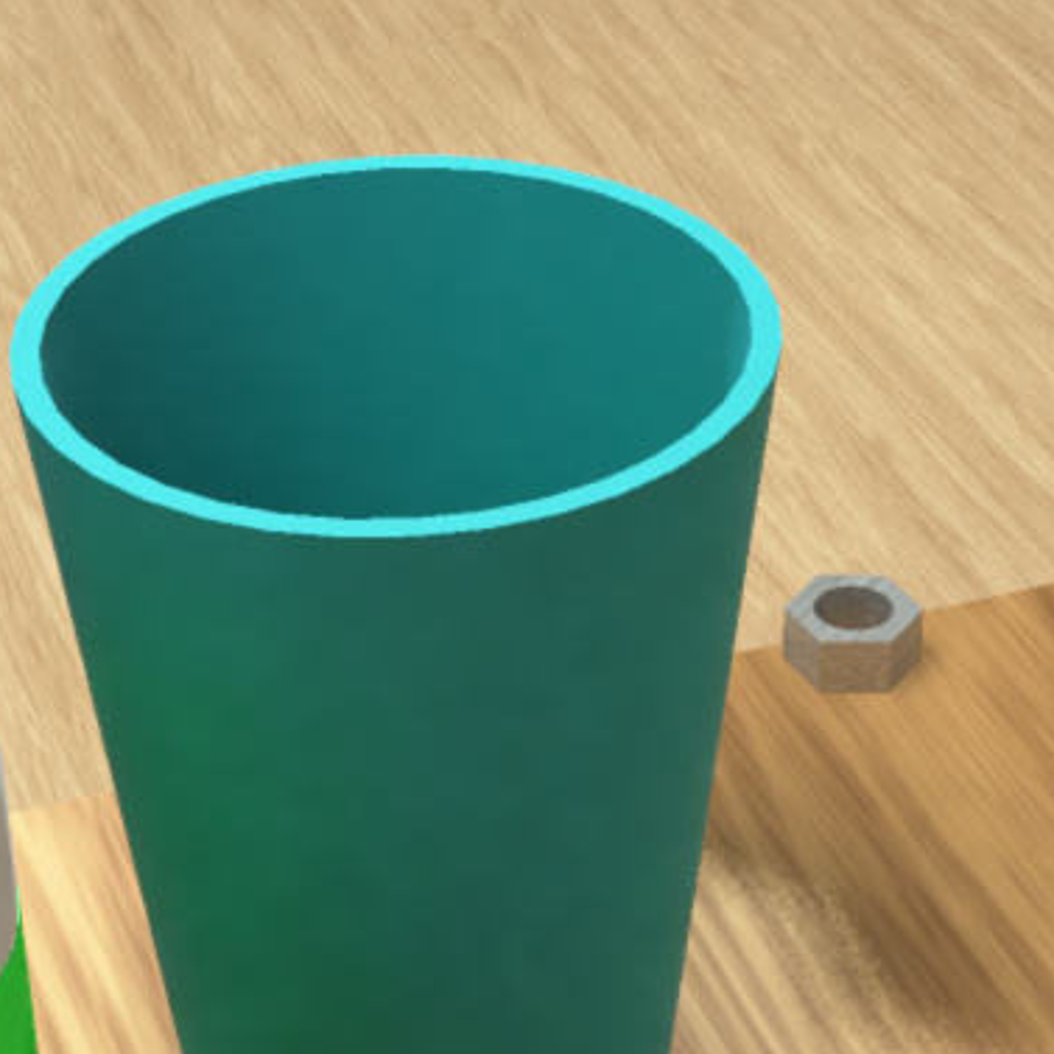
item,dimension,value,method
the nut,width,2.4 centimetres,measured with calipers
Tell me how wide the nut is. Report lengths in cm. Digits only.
2.4
